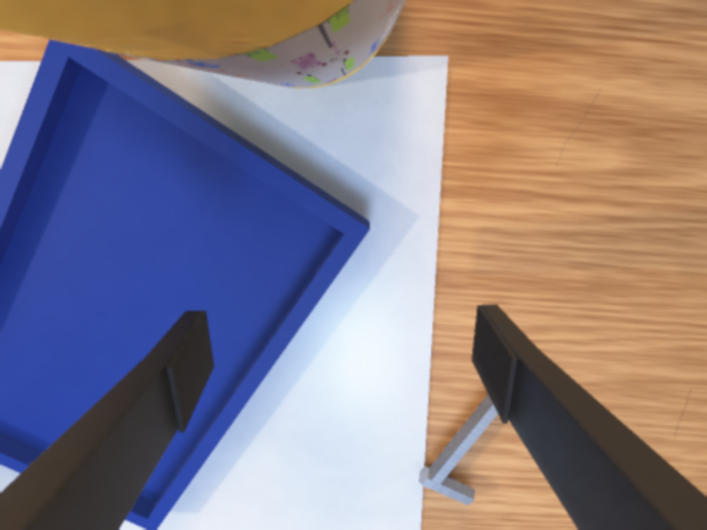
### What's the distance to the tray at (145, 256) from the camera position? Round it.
Approximately 0.17 m.

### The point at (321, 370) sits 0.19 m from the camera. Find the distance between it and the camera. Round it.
0.19 m.

